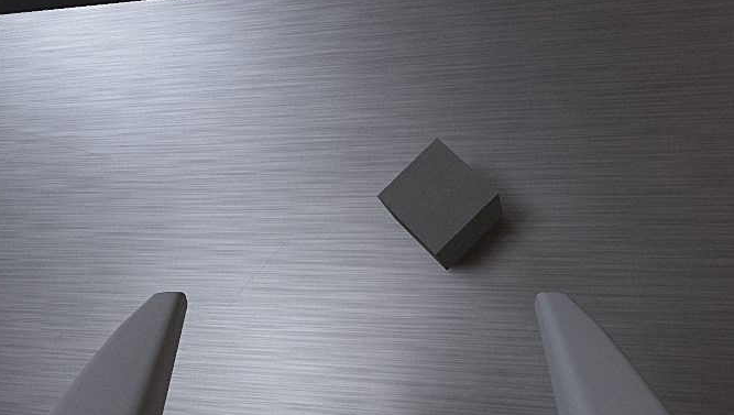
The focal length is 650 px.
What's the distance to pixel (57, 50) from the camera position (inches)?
13

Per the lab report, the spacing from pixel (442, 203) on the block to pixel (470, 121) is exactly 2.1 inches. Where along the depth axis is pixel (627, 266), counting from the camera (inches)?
9.3

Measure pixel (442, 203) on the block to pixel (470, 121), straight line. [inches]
2.1

